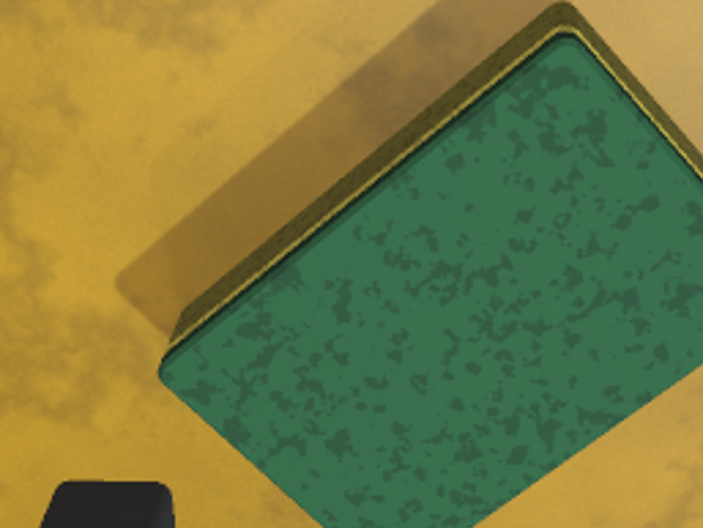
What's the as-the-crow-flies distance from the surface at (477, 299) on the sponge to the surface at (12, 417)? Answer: around 10.9 centimetres
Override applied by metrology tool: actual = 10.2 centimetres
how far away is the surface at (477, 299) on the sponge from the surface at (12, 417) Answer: 10.2 centimetres
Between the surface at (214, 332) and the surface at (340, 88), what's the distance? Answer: around 4.8 centimetres
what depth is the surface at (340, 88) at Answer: around 26.3 centimetres
